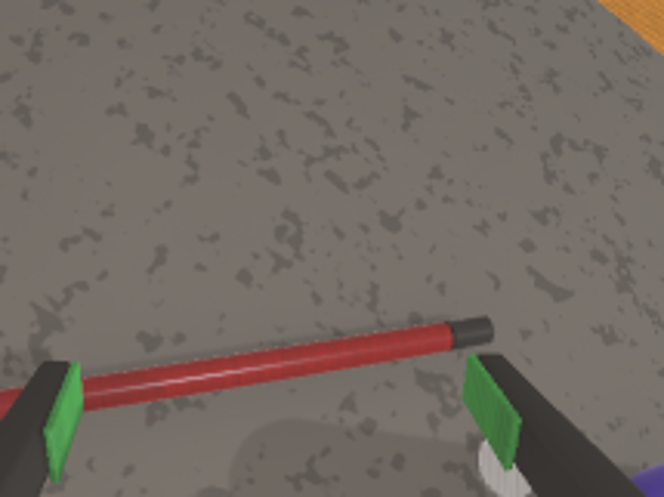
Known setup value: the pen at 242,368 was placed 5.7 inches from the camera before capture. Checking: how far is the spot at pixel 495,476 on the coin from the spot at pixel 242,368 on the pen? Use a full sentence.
Taking depth into account, the spot at pixel 495,476 on the coin and the spot at pixel 242,368 on the pen are 2.4 inches apart.
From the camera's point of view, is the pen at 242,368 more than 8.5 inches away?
No.
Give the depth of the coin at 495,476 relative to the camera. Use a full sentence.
Seen from the camera, the coin at 495,476 lies at a depth of 6.2 inches.
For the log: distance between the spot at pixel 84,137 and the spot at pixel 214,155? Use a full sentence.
A straight line from the spot at pixel 84,137 to the spot at pixel 214,155 would be 1.2 inches long.
